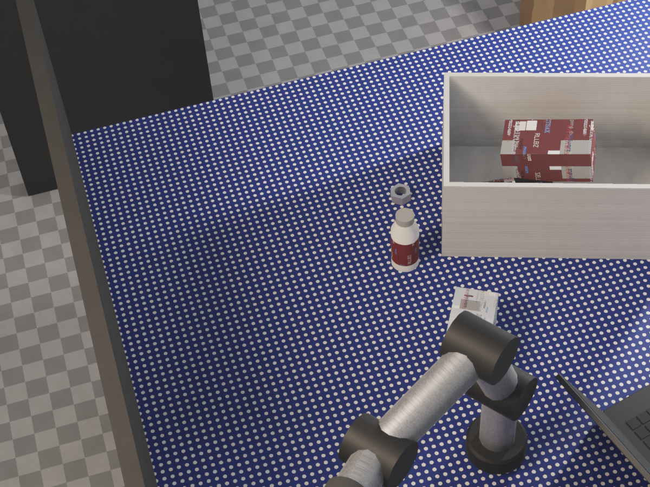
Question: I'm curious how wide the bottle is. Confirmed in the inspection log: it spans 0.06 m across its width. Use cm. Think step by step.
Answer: Actual span: about 6.0 cm (from the question)
There's nothing to calculate: the width is 6.0 cm.
